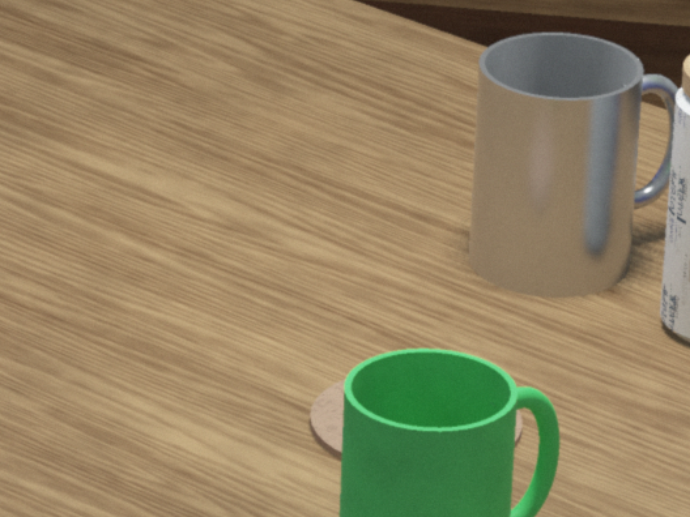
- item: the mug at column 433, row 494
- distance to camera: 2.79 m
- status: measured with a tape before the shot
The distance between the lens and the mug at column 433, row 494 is 2.79 m.
